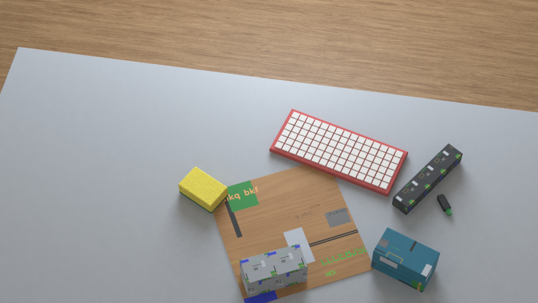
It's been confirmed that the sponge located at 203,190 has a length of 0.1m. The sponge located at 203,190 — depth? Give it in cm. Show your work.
True size = 10.0 cm (given)
Opposite edges: (184, 177), (221, 202)
Size in the image = √((221 − 184)² + (202 − 177)²) = 45 px
Focal length ≈ 1010 px
Depth = focal length × true size ÷ size in the image = 1010 × 10.0 ÷ 45 = 224.4 cm
